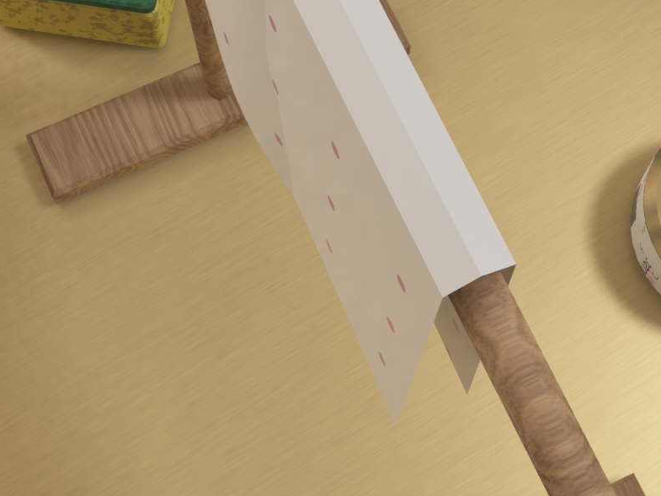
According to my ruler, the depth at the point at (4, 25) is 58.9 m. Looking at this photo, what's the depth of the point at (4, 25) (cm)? That 58.9 m doesn't fit this picture. I'd estimate 58.9 cm.
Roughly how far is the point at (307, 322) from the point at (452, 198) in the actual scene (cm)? approx. 30.8 cm
